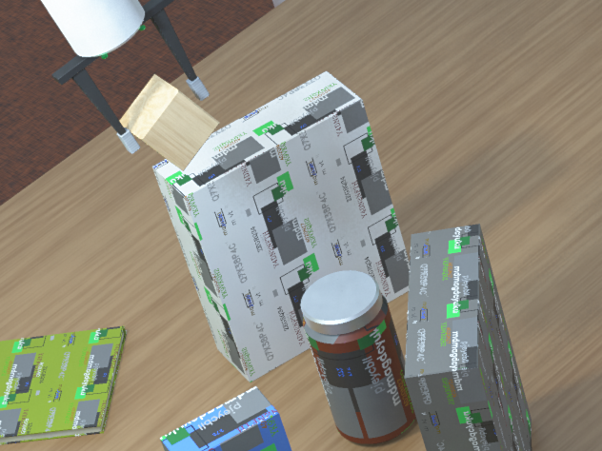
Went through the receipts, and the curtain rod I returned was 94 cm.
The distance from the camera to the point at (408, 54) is 253 cm.
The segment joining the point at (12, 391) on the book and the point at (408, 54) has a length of 54 cm.
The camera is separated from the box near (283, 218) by 214 cm.
